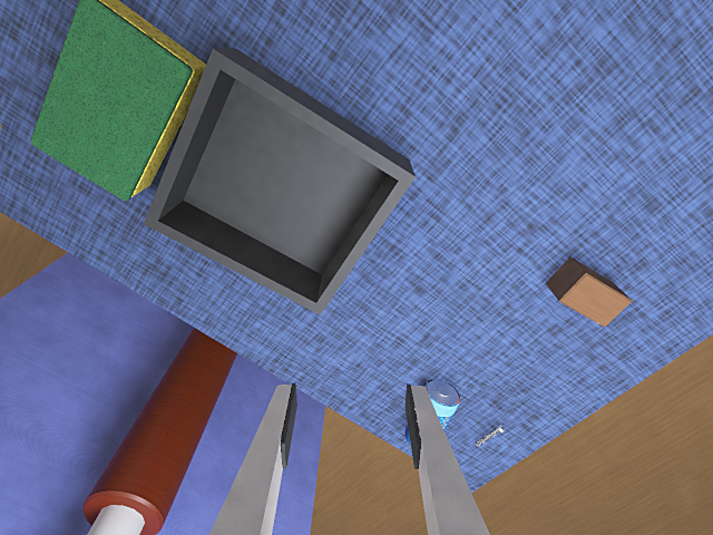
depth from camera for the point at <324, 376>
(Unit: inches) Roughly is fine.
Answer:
15 in.
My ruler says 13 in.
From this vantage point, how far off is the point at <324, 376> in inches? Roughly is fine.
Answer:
13 in.
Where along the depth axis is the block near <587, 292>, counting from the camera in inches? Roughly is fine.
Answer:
10 in.
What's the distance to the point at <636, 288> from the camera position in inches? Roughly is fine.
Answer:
11 in.
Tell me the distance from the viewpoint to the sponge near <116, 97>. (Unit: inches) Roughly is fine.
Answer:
8 in.
